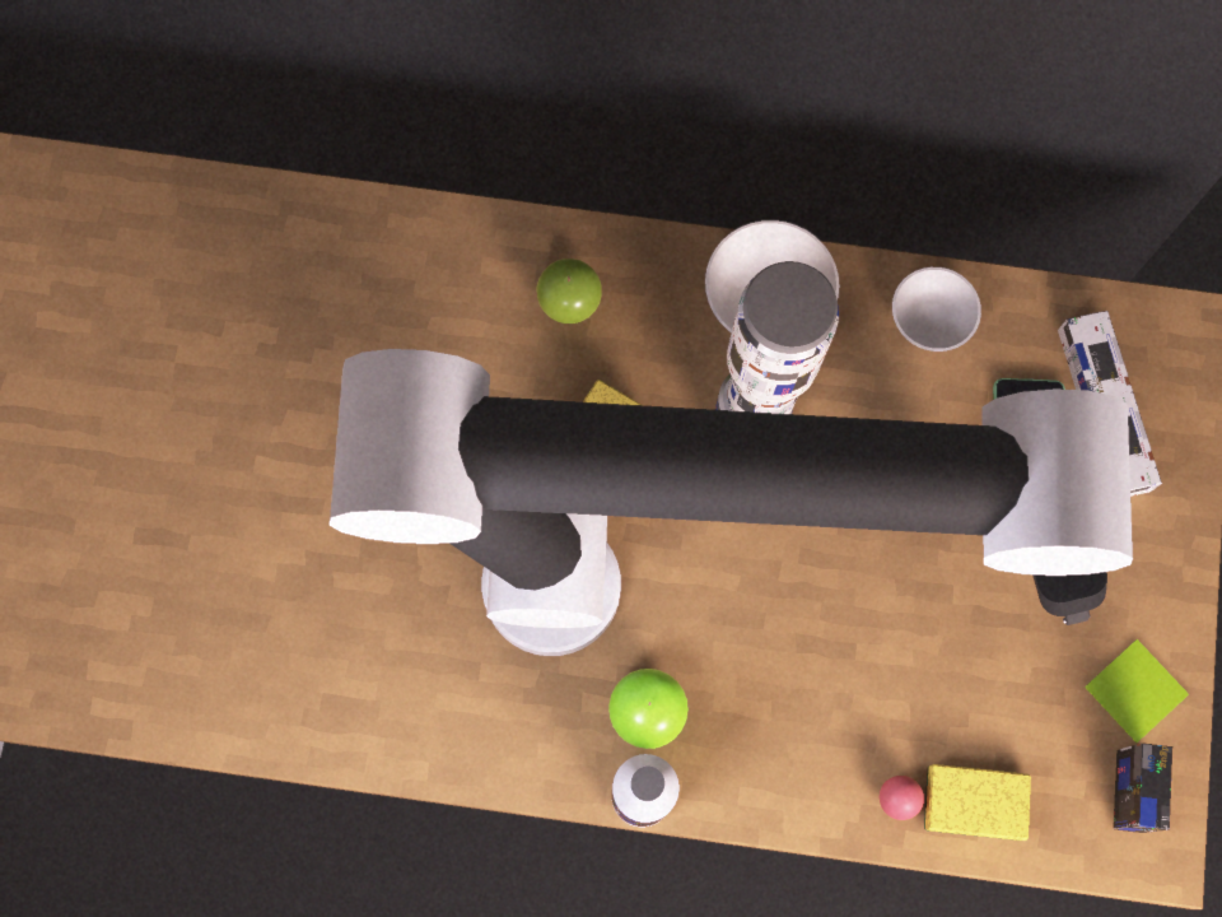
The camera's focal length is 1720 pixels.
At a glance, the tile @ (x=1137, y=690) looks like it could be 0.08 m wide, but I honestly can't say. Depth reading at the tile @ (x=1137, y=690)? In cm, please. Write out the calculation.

Real span: about 7.3 cm
Endpoints: (1110, 715), (1162, 666)
Span in the image = sqrt((1162 - 1110)^2 + (715 - 666)^2) = 71 px
Depth = focal length * real span / span in the image = 1720 * 7.3 / 71 = 176.8 cm
